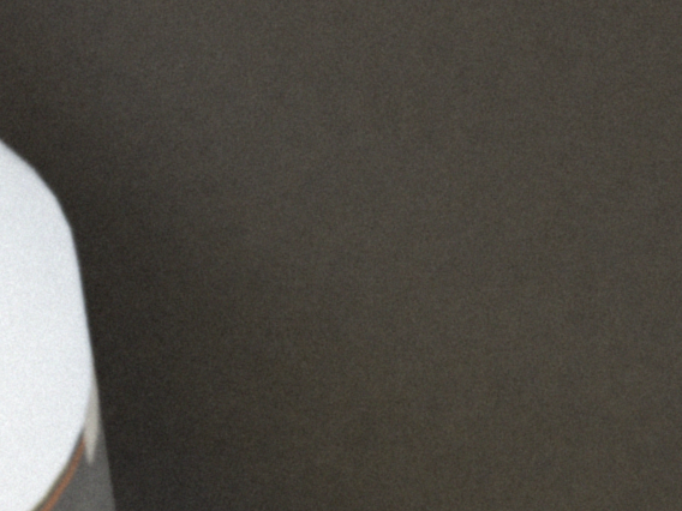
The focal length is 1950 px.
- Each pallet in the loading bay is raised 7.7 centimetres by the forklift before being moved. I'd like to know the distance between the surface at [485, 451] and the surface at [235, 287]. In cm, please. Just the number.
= 3.7
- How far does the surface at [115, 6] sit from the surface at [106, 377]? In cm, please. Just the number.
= 8
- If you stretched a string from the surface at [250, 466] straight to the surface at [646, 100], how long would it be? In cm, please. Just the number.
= 11.3
